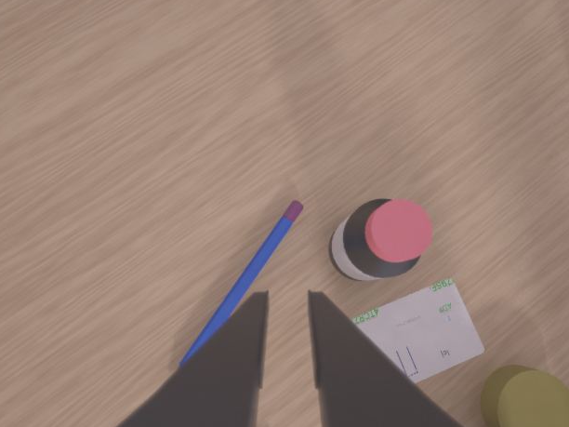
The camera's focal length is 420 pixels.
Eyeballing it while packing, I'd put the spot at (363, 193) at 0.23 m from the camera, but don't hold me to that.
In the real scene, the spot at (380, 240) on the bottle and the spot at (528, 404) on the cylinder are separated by 0.16 m, point to point.
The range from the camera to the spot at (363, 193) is 0.3 m.
